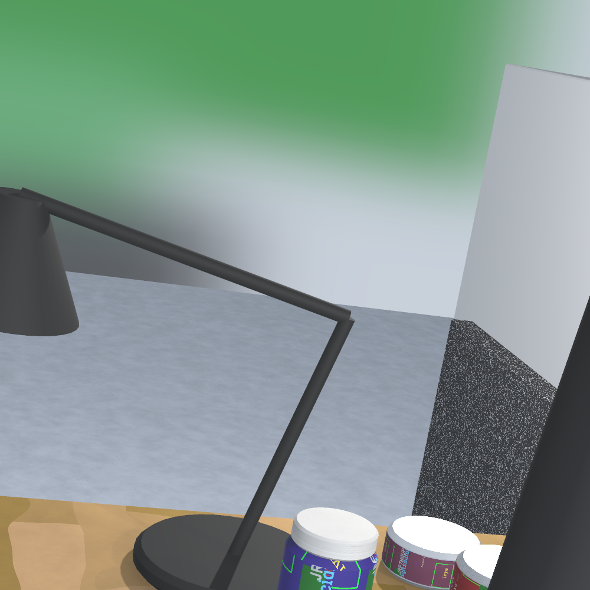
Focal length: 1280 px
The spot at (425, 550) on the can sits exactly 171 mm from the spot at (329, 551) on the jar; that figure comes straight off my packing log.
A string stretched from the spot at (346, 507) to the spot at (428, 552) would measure 1785 mm.
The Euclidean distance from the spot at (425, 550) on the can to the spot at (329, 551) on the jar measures 171 mm.
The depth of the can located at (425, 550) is 850 mm.
